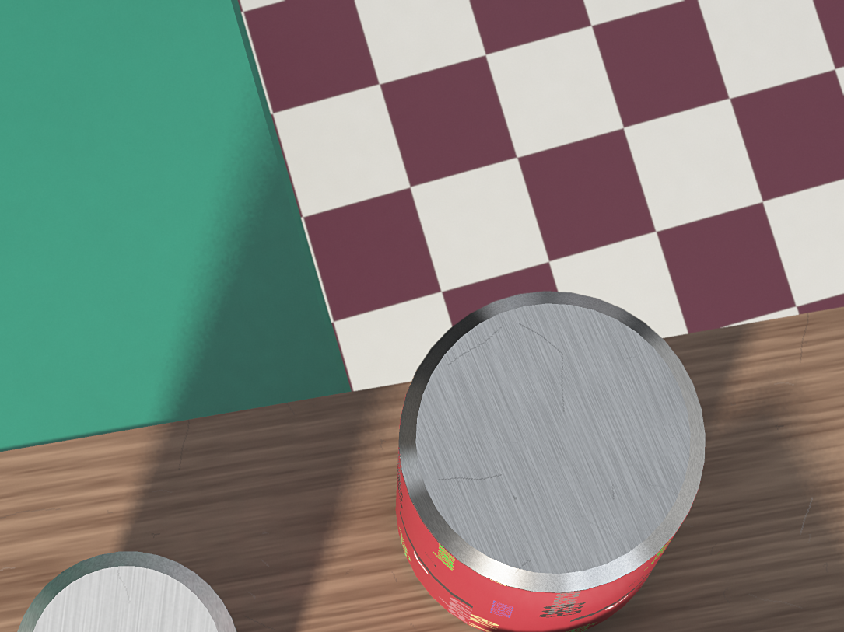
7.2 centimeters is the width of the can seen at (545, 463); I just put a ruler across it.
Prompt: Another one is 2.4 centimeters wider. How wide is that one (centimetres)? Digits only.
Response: 9.6

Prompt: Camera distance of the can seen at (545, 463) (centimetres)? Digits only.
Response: 75.4

